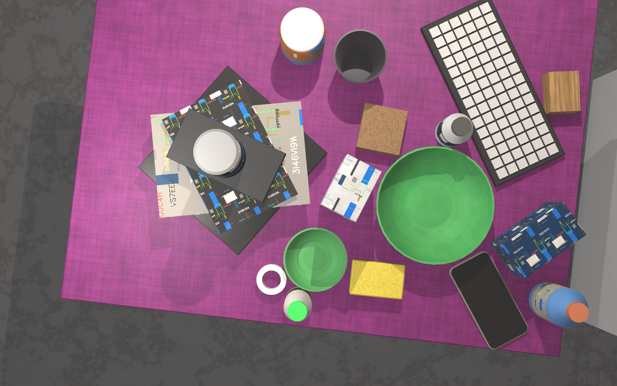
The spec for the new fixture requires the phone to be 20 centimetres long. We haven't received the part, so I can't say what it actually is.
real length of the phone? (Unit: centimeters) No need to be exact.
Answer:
It's 16 centimetres long.
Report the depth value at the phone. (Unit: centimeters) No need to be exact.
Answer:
129 centimetres.
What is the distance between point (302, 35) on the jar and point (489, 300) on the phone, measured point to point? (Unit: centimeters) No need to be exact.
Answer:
Looks like 54 centimetres.
